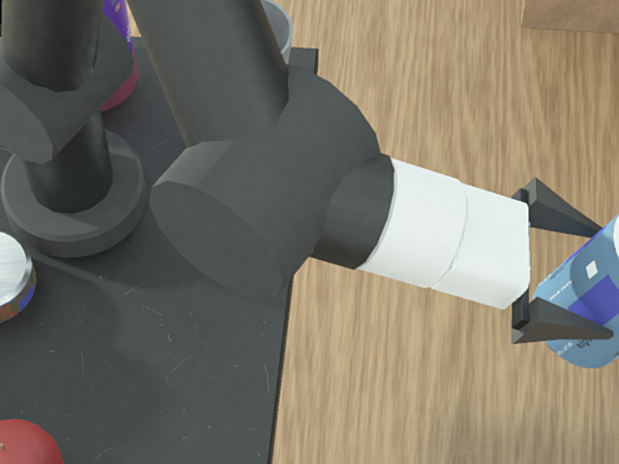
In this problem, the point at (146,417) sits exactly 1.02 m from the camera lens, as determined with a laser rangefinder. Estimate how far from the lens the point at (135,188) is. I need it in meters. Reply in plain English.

Relative to the camera, the point at (135,188) sits at a depth of 1.09 m.

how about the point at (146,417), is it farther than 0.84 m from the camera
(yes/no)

Yes.

